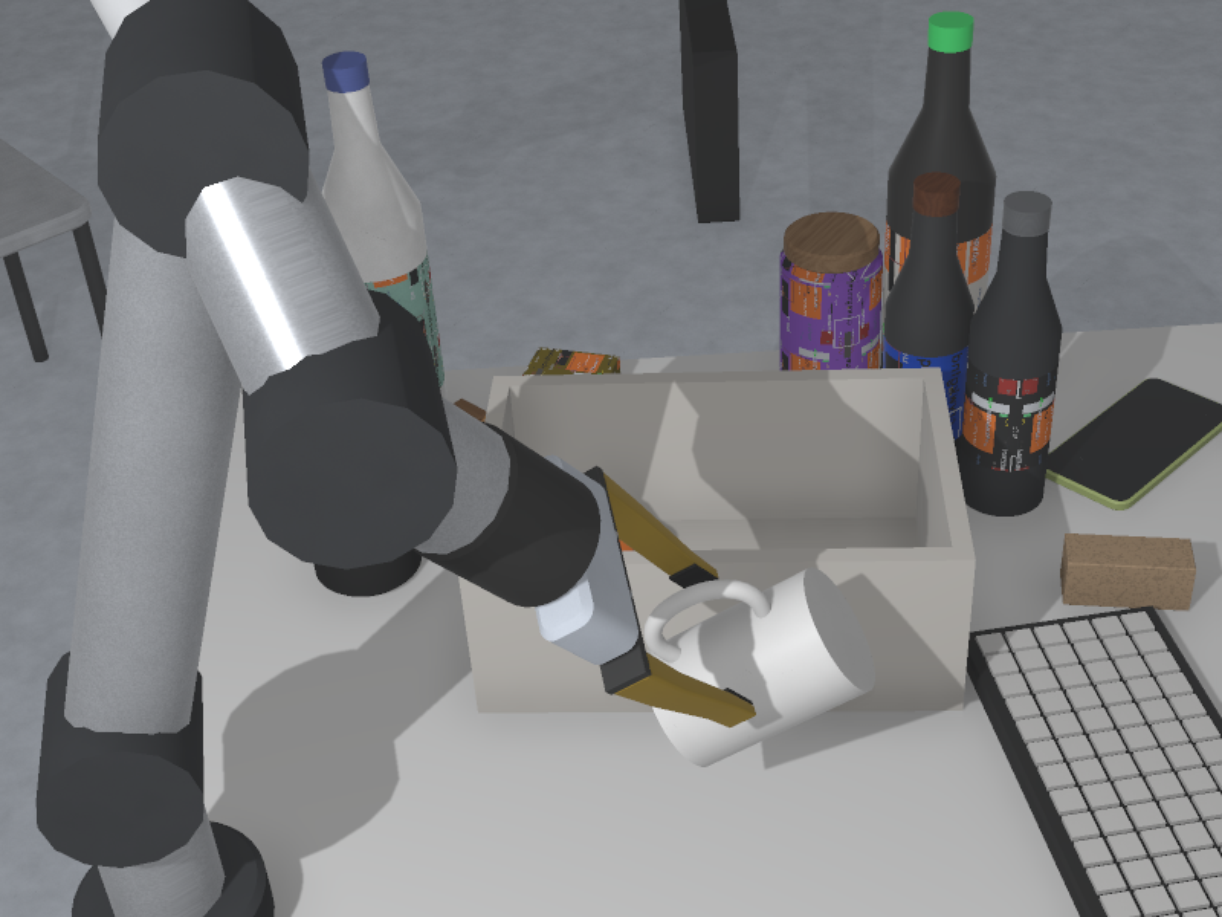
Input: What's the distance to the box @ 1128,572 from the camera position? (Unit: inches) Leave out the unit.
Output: 43.5
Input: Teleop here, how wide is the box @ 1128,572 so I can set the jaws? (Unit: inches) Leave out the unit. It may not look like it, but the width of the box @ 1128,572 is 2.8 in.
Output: 2.8
